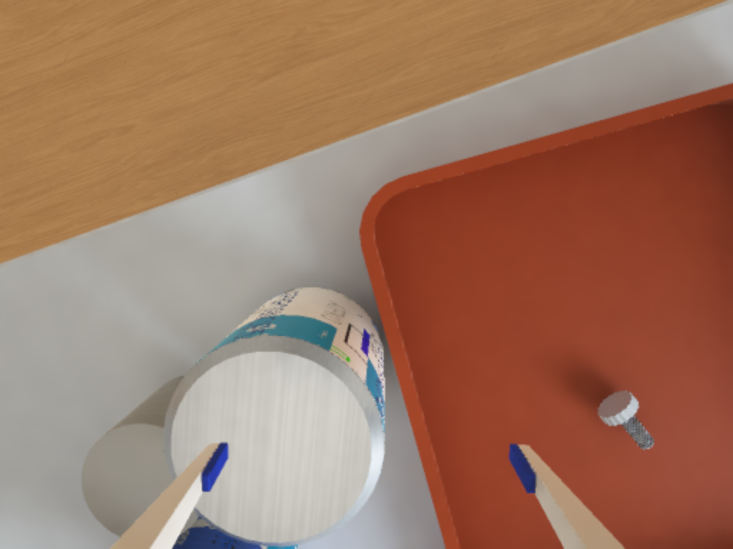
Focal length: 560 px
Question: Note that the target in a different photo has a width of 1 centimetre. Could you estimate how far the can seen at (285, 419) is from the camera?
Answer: 18 centimetres

